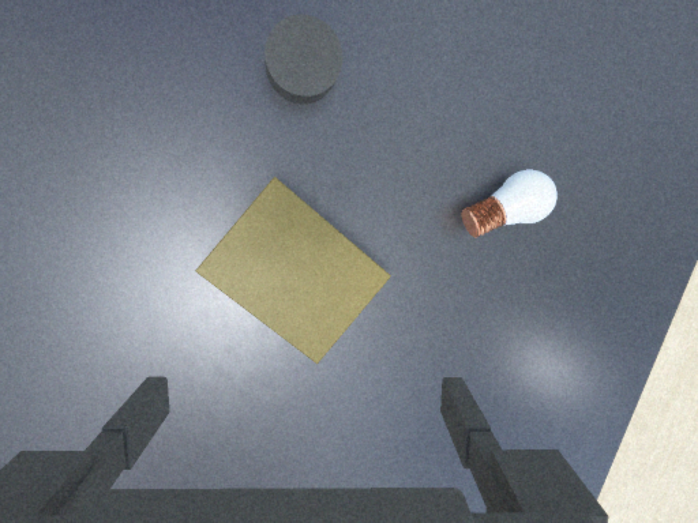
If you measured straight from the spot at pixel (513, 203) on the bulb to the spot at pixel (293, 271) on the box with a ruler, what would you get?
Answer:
17.8 centimeters
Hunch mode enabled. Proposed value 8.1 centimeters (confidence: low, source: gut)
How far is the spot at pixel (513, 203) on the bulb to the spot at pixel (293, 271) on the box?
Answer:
17.8 centimeters
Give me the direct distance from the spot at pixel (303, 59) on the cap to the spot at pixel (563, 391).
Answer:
36.8 centimeters
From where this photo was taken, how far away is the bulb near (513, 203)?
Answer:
35.5 centimeters
